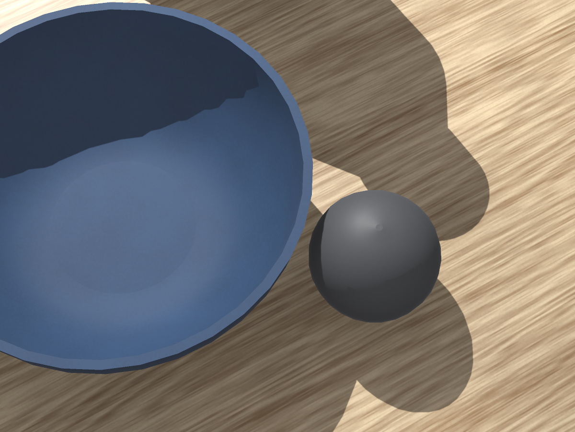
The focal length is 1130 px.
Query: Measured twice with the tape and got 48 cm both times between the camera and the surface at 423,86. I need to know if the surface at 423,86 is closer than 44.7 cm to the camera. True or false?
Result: False
